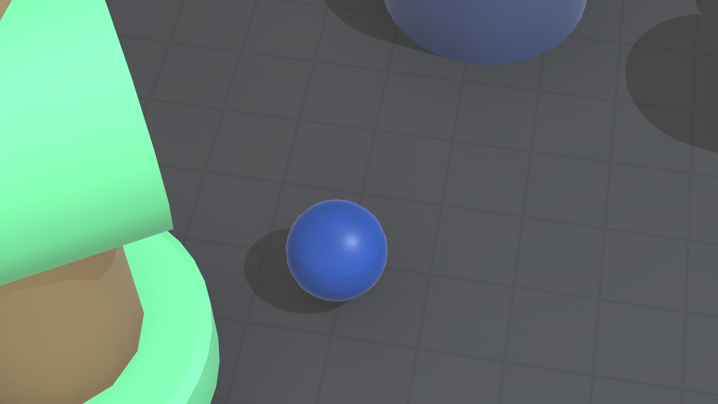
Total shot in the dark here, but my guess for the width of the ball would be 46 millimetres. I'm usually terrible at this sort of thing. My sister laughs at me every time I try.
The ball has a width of 39 millimetres.
